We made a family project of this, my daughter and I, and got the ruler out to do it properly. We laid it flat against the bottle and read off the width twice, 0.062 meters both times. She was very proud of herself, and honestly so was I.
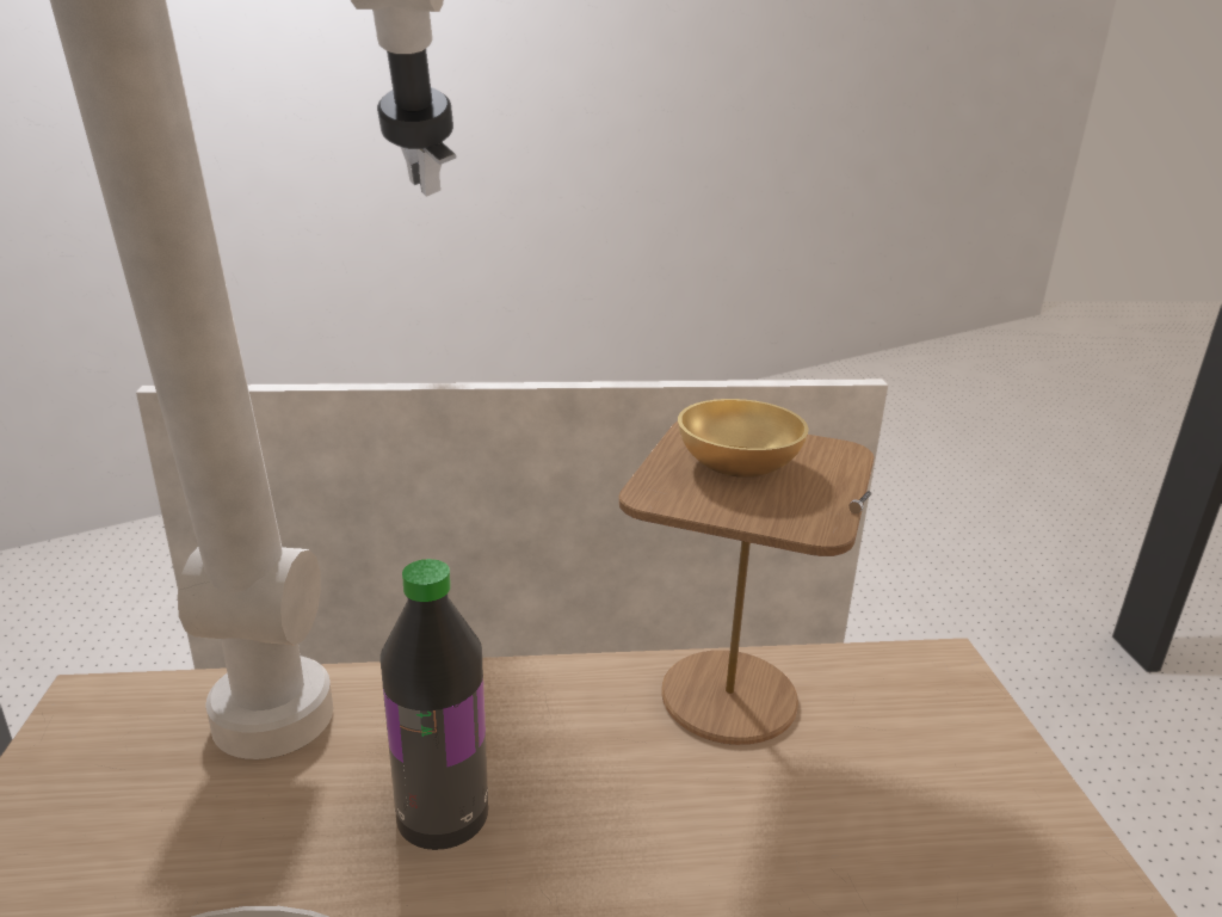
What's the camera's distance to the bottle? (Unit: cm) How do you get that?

Physical size = 6.2 cm (as stated)
Opposite edges: (385, 706), (484, 702)
Apparent size = √((484 − 385)² + (706 − 702)²) = 99 px
Focal length ≈ 900 px
Depth = focal length × physical size / apparent size = 900 × 6.2 / 99 = 56.4 cm
